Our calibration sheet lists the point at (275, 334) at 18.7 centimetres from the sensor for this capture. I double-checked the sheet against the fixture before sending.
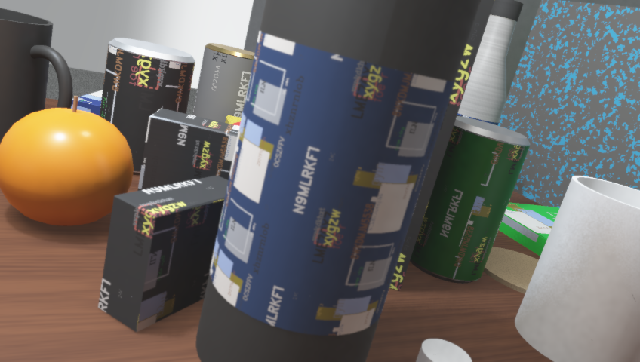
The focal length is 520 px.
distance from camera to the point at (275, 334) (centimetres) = 18.7
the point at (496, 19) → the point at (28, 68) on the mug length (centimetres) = 35.2
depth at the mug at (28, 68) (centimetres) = 34.5
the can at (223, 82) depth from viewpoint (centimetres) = 52.9
